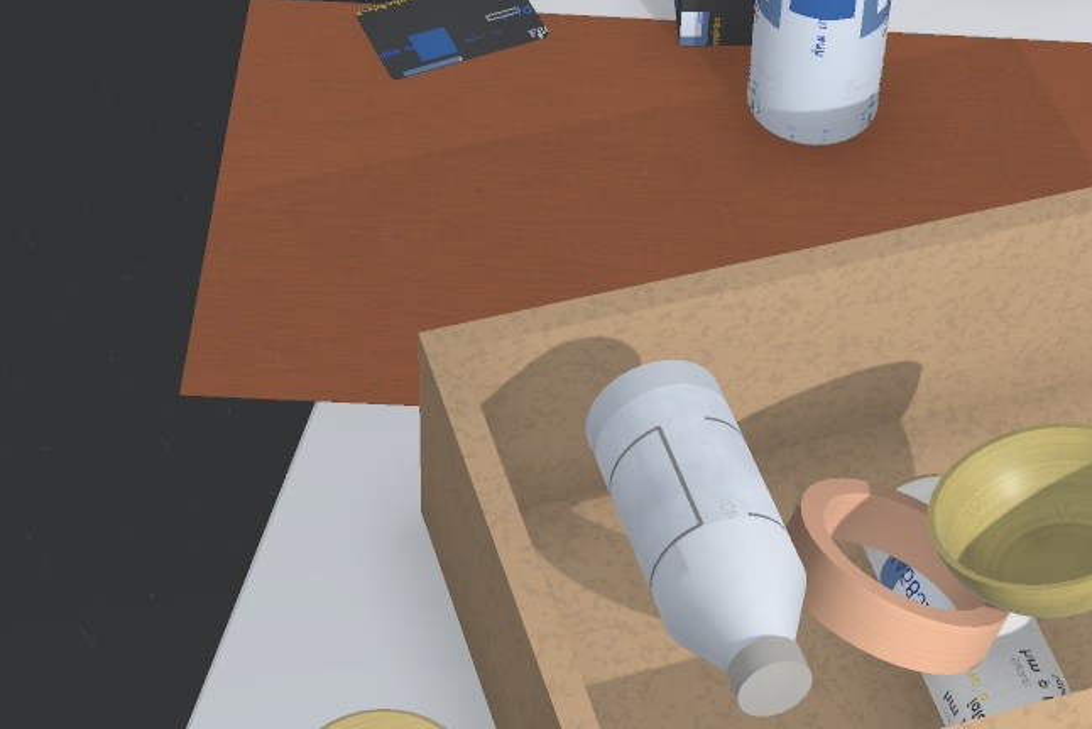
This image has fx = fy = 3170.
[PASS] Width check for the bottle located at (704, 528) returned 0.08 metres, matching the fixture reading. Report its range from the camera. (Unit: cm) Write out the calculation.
Real size ~ 8.0 cm (as stated)
Endpoints: (643, 570), (775, 509)
Apparent size = sqrt((775 - 643)**2 + (570 - 509)**2) = 145 px
Depth = focal length * real size / apparent size = 3170 * 8.0 / 145 = 174.9 cm
